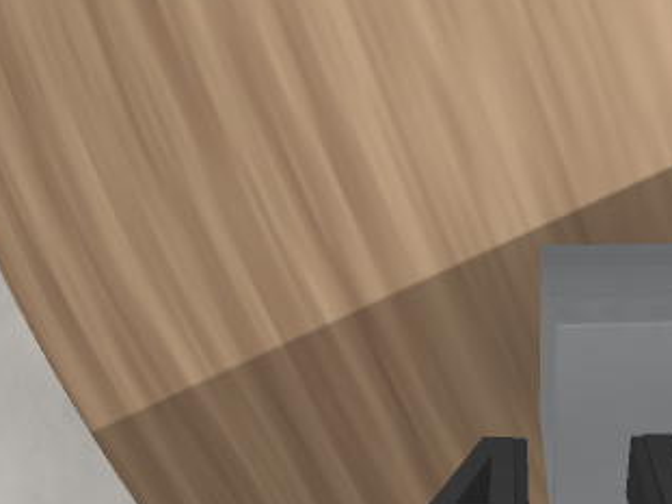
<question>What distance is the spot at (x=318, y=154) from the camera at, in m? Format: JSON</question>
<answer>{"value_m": 0.152}</answer>
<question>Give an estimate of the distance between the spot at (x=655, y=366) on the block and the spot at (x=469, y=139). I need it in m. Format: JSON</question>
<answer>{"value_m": 0.06}</answer>
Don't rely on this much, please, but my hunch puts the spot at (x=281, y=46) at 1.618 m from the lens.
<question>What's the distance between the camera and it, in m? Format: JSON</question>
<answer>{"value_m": 0.146}</answer>
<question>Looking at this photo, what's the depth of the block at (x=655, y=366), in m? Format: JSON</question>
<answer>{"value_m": 0.109}</answer>
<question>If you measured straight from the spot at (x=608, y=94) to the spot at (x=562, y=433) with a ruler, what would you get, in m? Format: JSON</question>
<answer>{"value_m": 0.068}</answer>
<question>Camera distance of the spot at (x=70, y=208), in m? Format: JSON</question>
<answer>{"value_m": 0.169}</answer>
